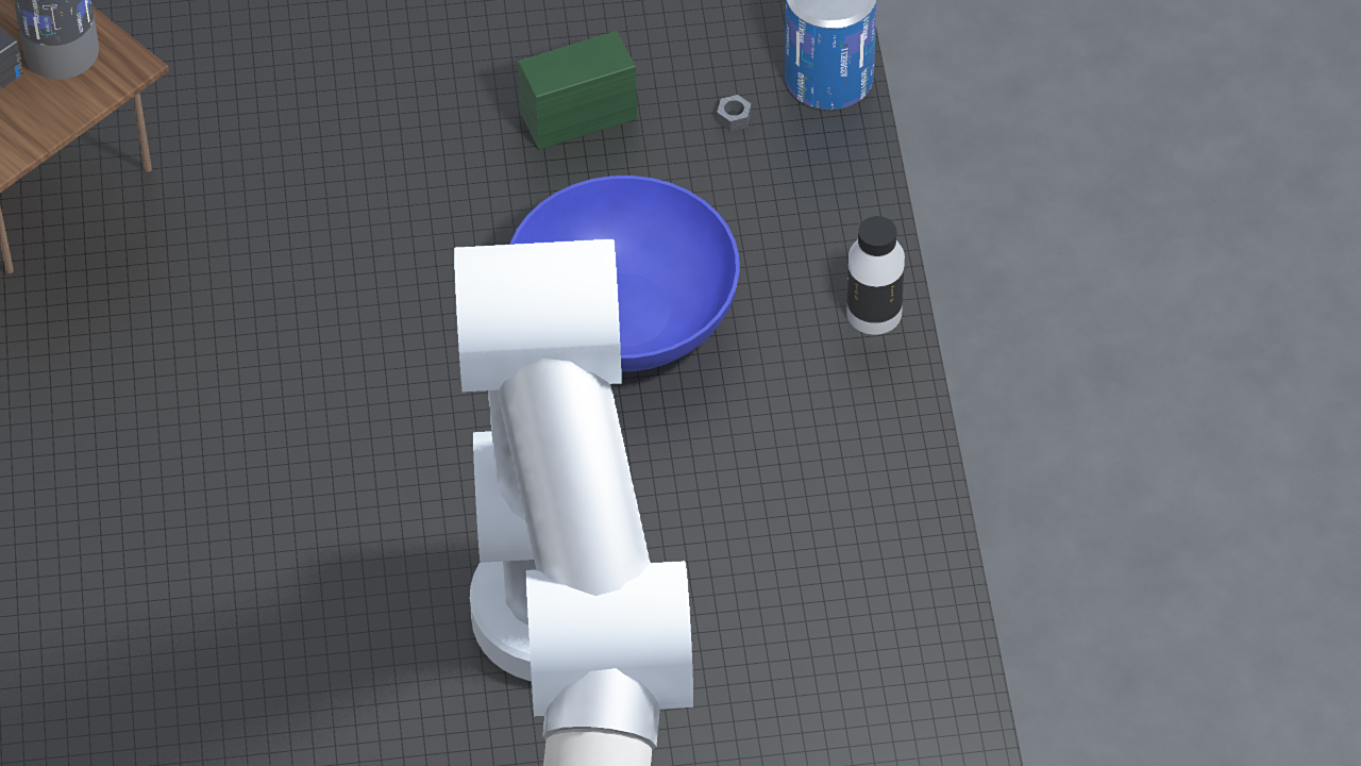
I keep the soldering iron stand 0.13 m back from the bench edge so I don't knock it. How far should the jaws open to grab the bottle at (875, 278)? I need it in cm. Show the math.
Distance from the camera ≈ 353.9 cm
Endpoints: (847, 273), (902, 276)
Size in pixels = √((902 − 847)² + (276 − 273)²) = 55 px
Focal length ≈ 4500 px
Real size = distance from the camera × size in pixels ÷ focal length = 353.9 × 55 ÷ 4500 = 4.3 cm
